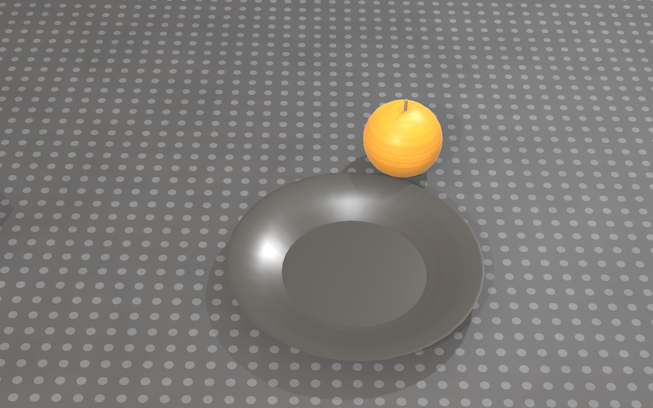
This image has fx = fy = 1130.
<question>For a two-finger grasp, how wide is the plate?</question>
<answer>186 mm</answer>
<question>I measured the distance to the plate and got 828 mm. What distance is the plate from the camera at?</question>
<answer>828 mm</answer>
